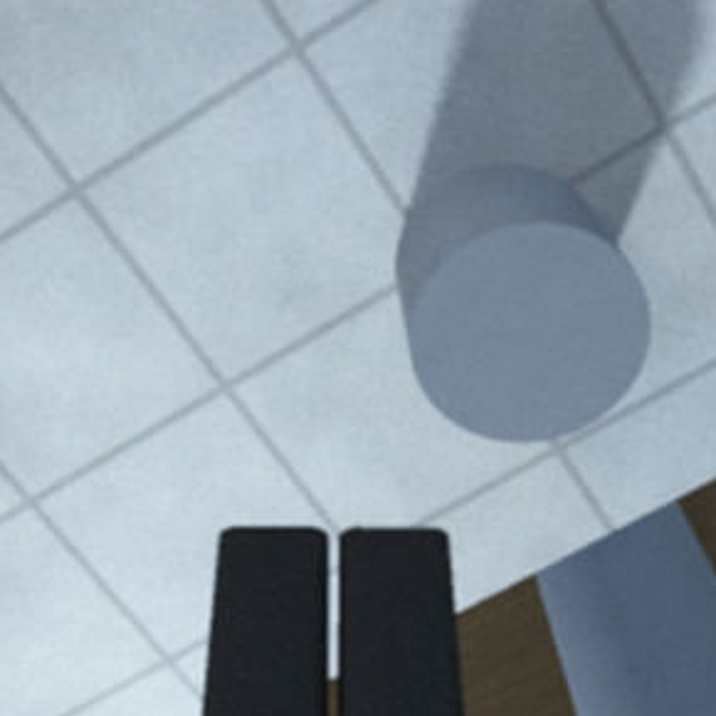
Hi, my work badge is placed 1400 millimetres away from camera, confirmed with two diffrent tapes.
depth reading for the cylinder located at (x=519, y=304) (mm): 162
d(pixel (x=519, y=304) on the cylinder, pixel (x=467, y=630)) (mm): 627
